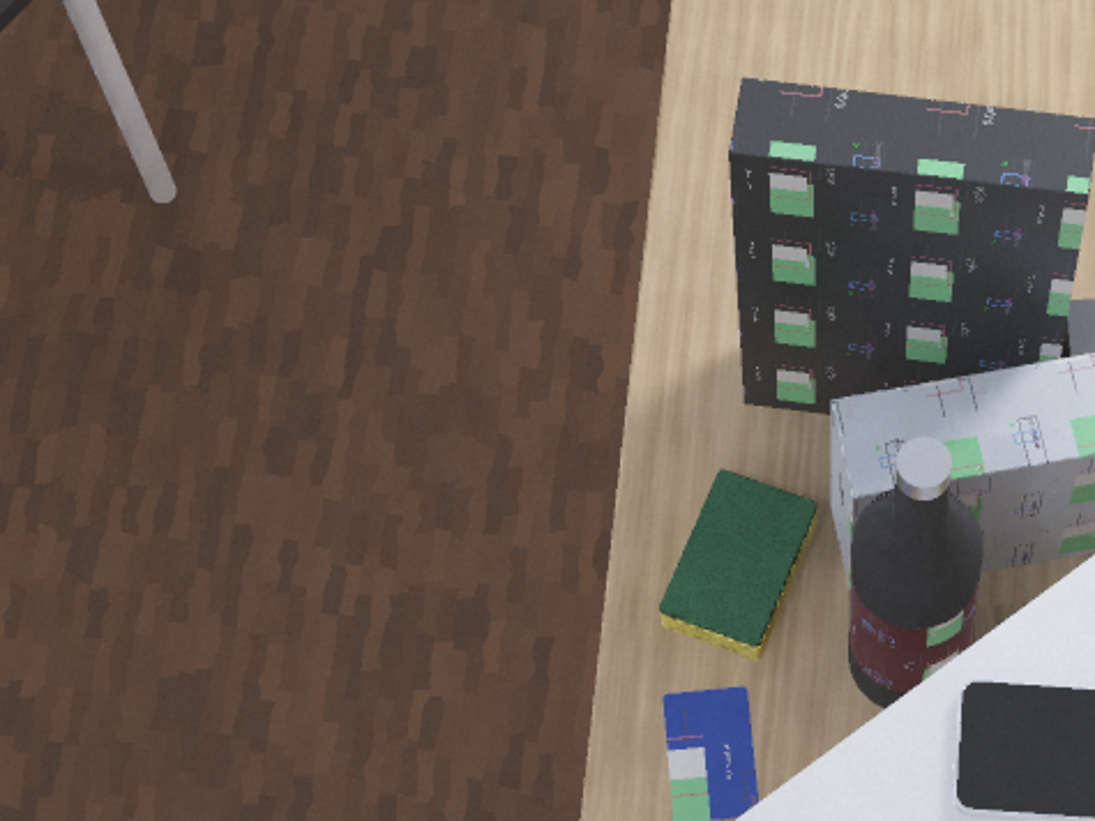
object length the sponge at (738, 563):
0.11 metres
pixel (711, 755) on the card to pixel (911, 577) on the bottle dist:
0.24 metres
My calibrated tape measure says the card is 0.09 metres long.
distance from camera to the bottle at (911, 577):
1.65 metres
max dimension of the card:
0.09 metres
